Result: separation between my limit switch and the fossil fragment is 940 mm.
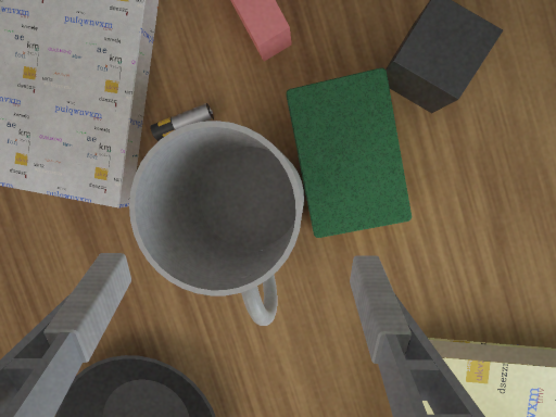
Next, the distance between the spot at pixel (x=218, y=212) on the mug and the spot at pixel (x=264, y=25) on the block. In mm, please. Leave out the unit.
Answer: 146
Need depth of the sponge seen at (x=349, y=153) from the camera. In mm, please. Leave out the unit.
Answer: 248
